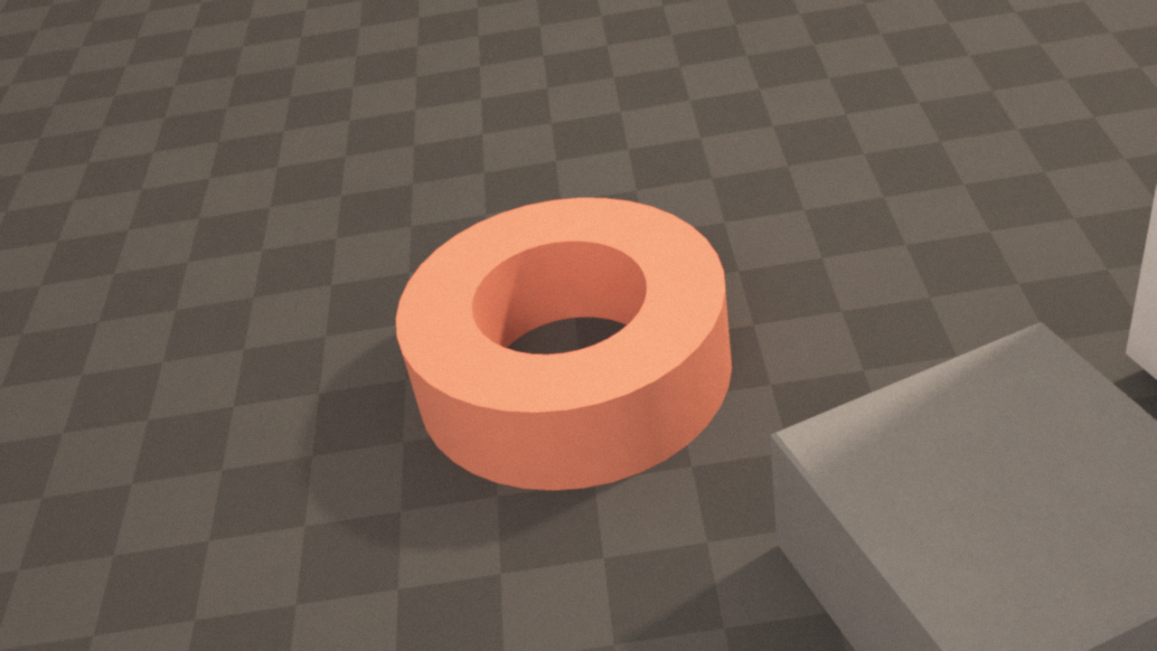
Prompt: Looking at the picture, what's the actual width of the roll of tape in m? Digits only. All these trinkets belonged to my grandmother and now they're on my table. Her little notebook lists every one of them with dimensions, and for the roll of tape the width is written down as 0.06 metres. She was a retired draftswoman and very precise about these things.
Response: 0.06

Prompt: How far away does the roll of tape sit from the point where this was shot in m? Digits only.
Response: 0.225

